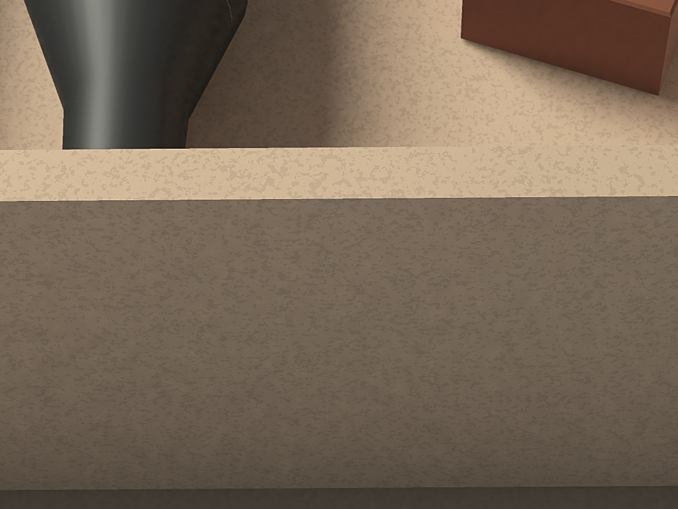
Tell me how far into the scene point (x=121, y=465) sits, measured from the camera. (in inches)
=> 20 inches
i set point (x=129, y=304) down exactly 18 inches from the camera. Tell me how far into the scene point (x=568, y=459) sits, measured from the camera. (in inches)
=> 20 inches
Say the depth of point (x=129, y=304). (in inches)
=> 18 inches
